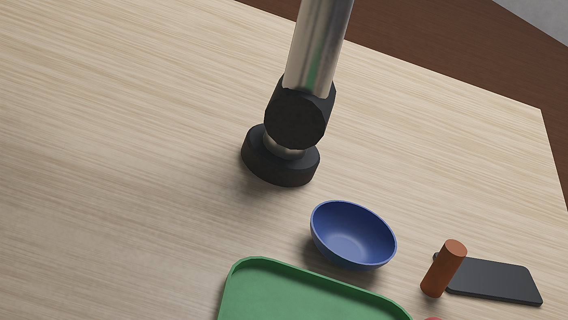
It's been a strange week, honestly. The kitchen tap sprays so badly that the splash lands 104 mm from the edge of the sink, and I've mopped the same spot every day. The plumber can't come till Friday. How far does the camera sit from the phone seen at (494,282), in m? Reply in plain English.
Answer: 1.311 meters or so.
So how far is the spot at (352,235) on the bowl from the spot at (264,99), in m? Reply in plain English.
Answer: approx 0.322 meters
